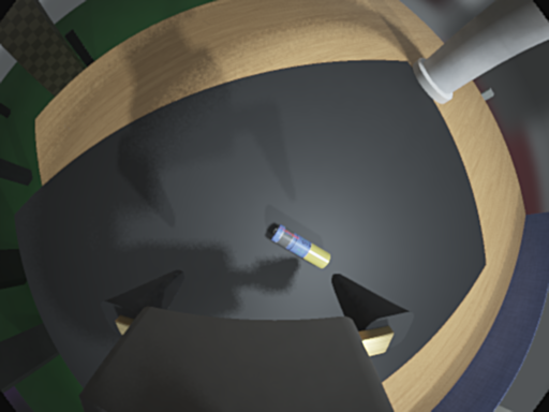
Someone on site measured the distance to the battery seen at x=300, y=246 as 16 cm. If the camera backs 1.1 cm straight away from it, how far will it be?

17.1 cm

